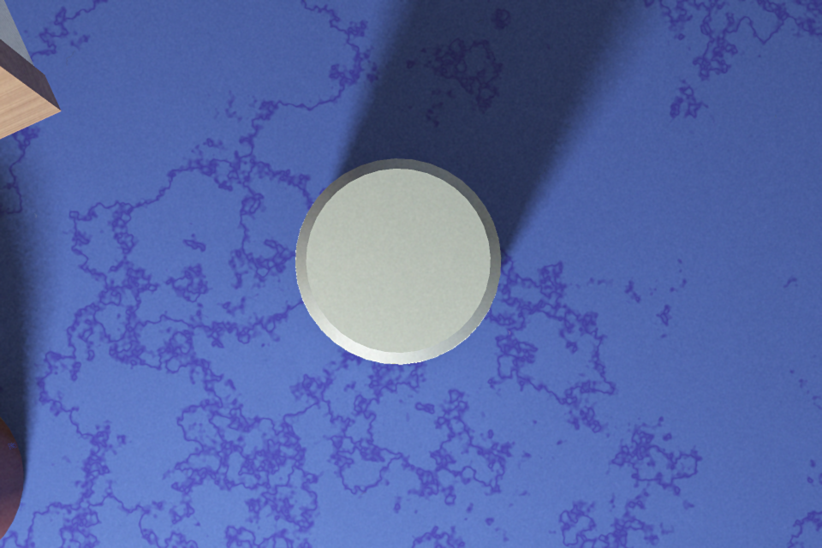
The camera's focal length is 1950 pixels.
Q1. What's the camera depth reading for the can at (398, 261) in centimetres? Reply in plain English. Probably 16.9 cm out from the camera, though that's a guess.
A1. Measured from the camera, the can at (398, 261) is 69.8 centimetres away.

